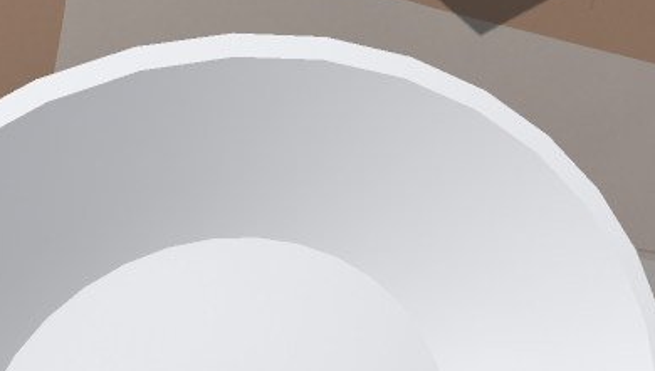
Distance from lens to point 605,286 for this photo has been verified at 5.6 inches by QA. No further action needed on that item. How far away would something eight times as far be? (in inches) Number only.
44.8
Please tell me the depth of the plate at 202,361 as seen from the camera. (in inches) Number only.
5.5
